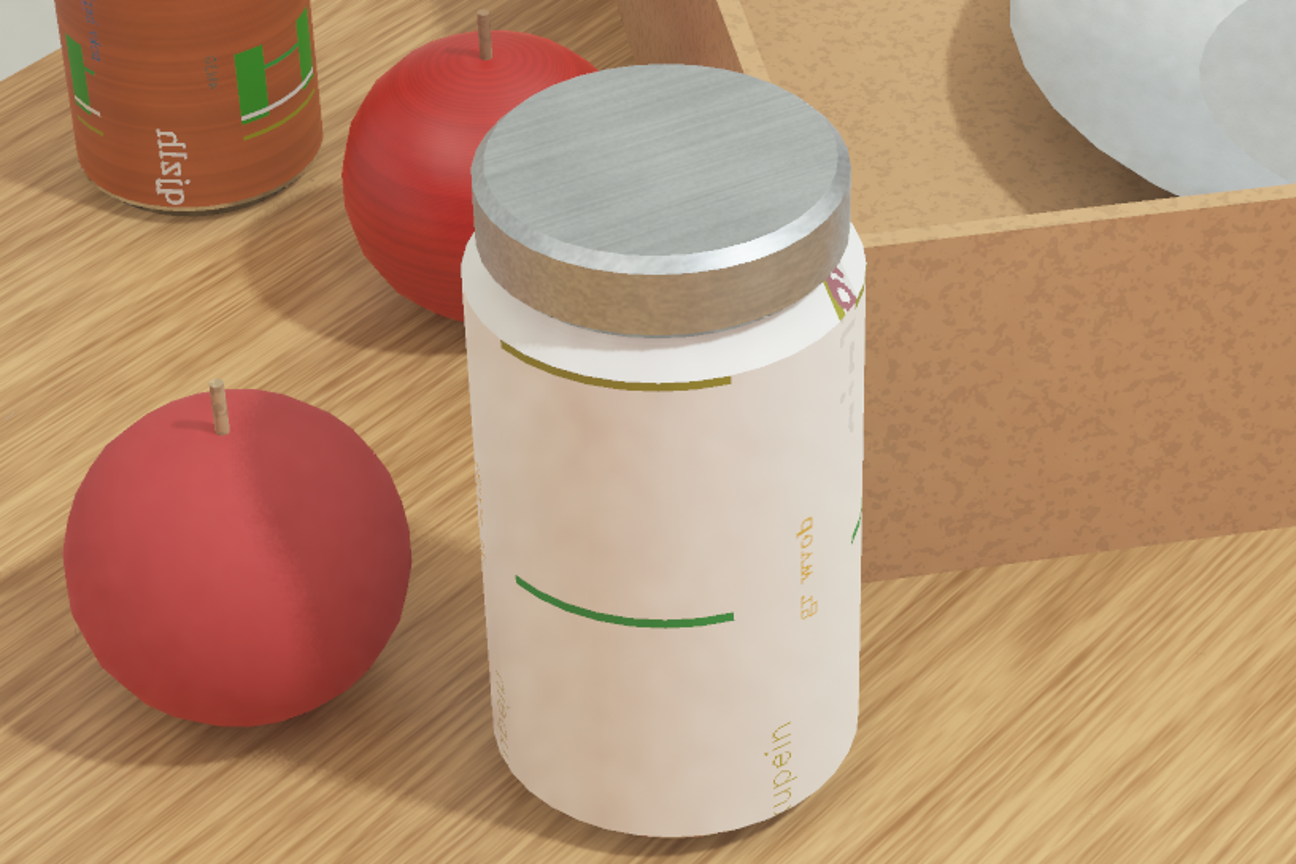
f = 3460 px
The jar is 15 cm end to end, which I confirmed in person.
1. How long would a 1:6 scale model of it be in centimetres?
2.5
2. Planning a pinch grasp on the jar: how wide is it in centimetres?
7.3
